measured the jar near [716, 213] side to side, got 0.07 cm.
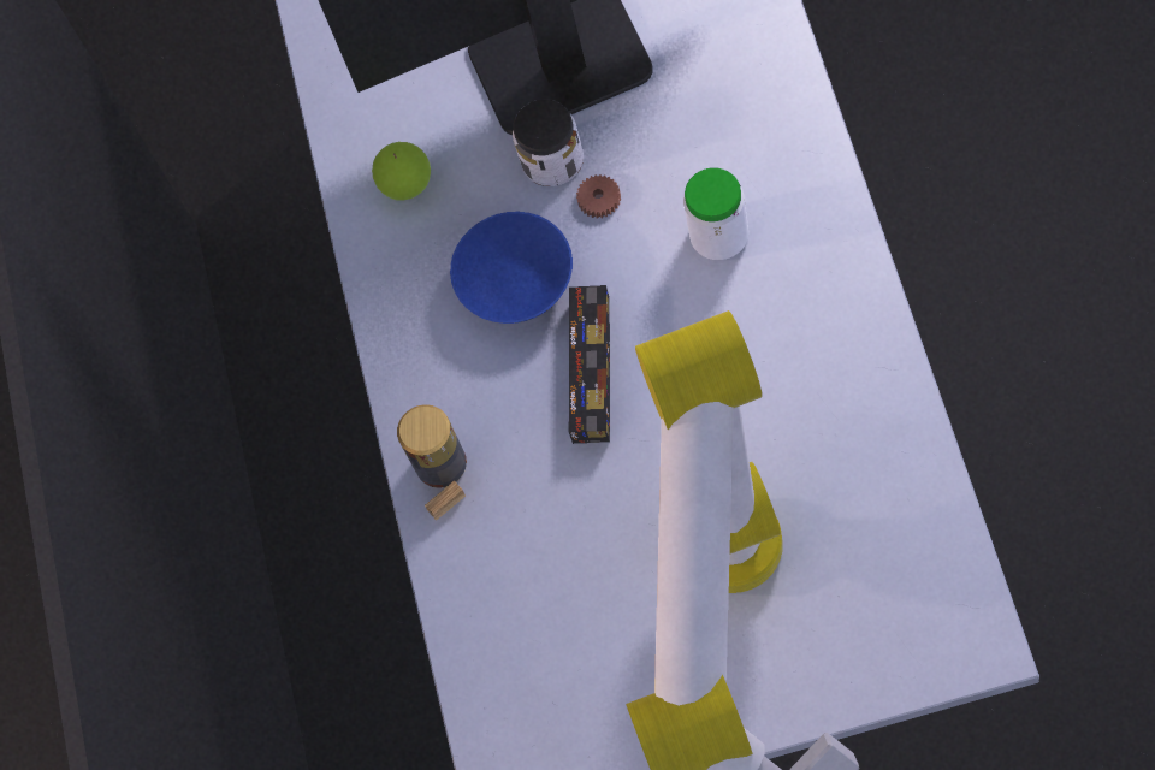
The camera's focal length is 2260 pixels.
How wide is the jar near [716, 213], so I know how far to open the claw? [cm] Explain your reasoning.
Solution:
0.07 cm can't be right, so I'll go by the picture.
Distance from the camera ≈ 282.4 cm
Opposite edges: (687, 218), (745, 209)
Size in pixels = √((745 − 687)² + (218 − 209)²) = 59 px
Real size = distance from the camera × size in pixels ÷ focal length = 282.4 × 59 ÷ 2260 = 7.4 cm
